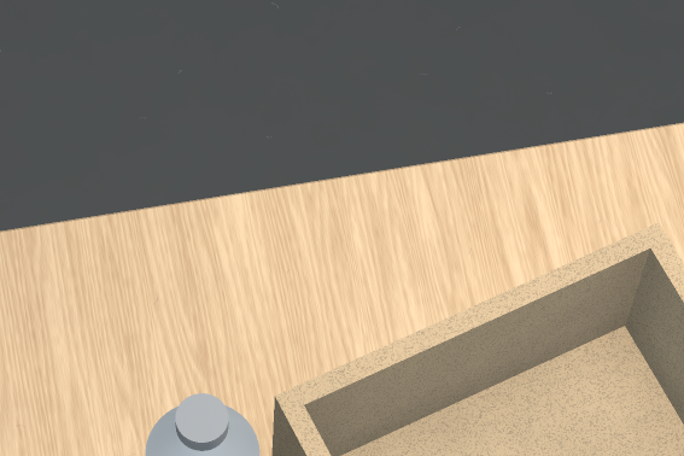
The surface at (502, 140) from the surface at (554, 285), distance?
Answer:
Close to 90 cm.
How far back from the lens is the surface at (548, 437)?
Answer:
Around 176 cm.
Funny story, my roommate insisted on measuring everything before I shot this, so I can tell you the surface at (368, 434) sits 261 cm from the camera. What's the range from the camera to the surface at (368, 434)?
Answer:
The camera is 261 cm from the surface at (368, 434).
